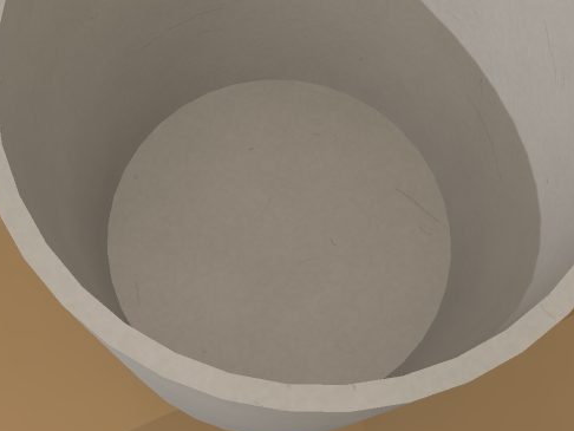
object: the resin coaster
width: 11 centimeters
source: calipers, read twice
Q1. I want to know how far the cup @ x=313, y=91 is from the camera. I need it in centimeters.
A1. 34 centimeters

